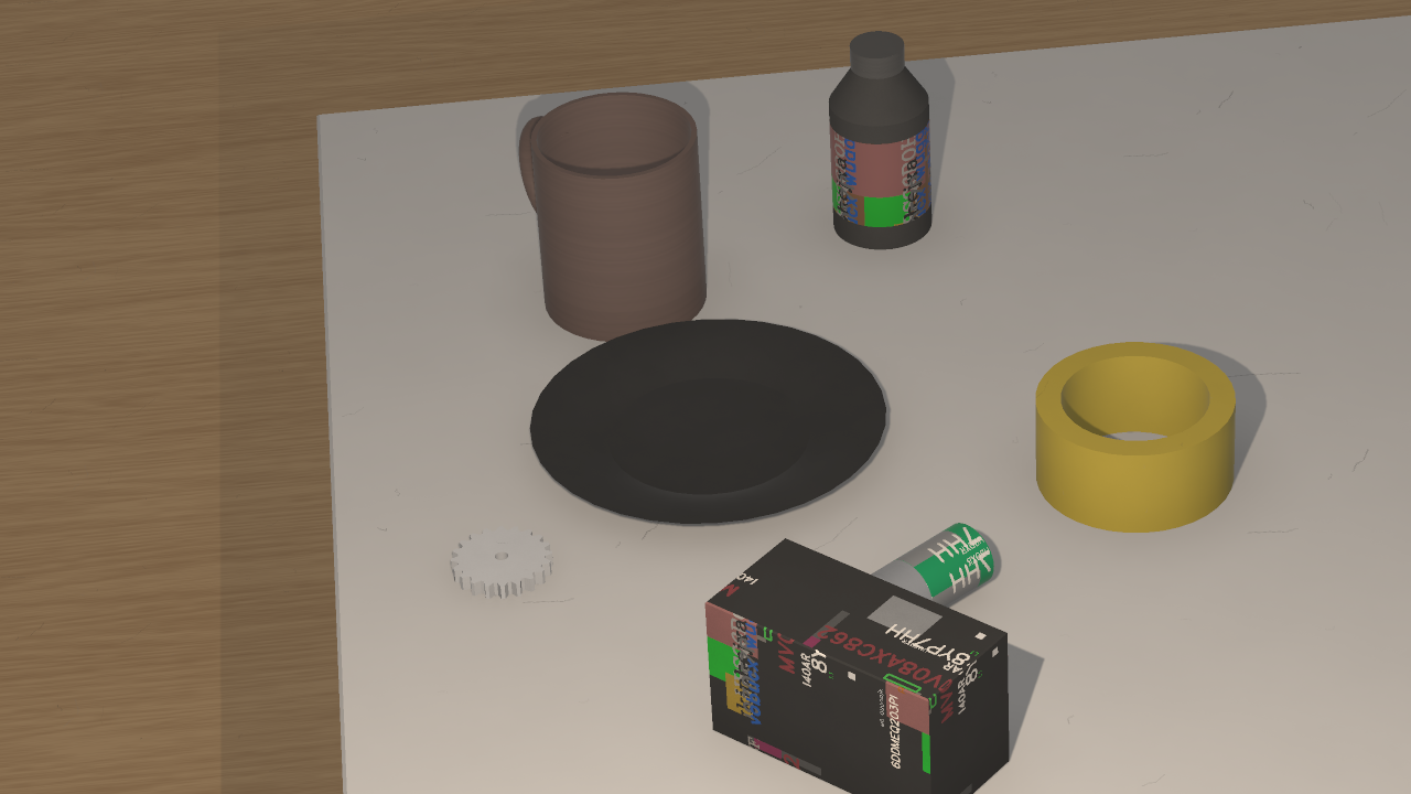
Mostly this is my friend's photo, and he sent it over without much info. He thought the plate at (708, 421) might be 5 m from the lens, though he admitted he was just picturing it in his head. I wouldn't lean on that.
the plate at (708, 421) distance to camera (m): 2.33
